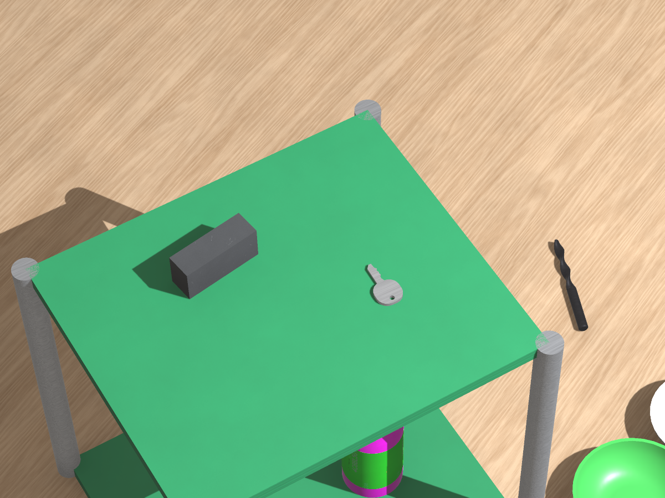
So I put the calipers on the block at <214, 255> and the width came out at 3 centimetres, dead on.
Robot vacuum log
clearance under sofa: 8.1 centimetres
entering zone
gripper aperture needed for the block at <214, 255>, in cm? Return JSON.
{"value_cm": 3}
